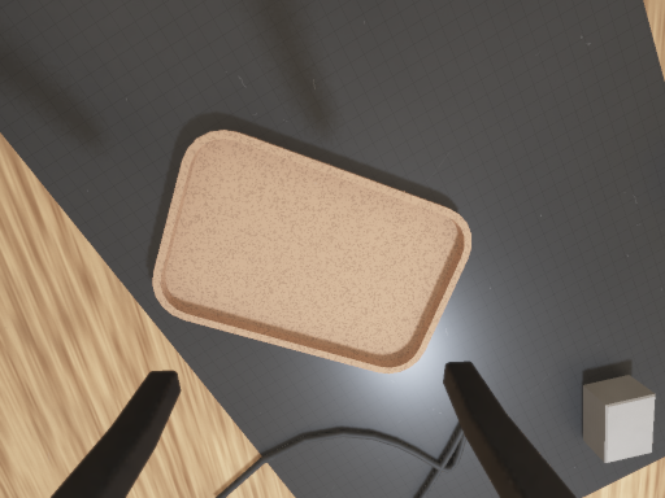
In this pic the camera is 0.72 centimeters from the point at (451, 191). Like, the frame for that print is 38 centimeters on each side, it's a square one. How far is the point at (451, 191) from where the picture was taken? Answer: About 22.8 centimeters, going by the photo. Is 0.72 centimeters a typo?
